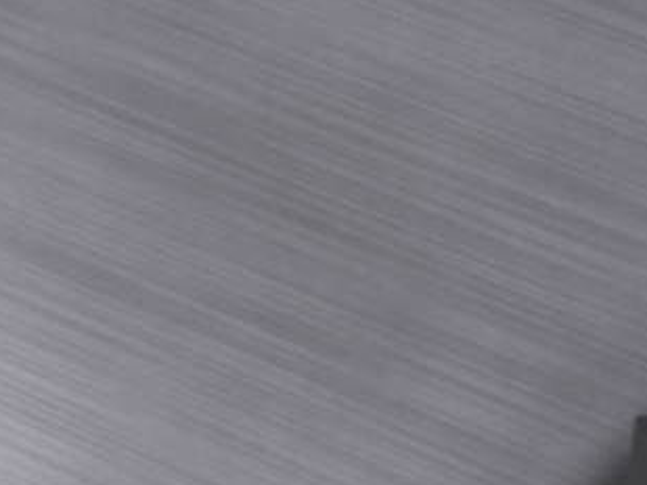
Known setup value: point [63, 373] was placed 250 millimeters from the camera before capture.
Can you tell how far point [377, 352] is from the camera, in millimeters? roughly 241 millimeters
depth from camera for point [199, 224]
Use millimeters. roughly 242 millimeters
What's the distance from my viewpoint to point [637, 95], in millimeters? roughly 229 millimeters
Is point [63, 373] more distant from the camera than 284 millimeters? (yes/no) no
